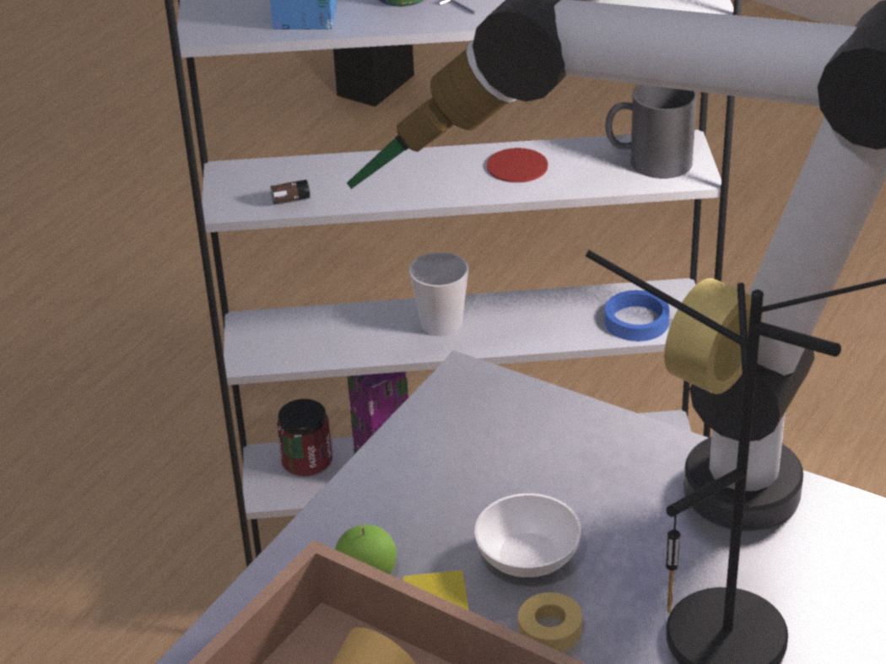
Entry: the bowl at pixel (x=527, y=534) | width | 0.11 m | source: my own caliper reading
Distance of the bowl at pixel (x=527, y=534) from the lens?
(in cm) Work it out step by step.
True size = 11.0 cm (given)
Endpoints: (475, 535), (580, 535)
Size in the image = 580 - 475 = 105 px
Focal length ~ 1770 px
Distance = focal length * true size / size in the image = 1770 * 11.0 / 105 = 185.4 cm
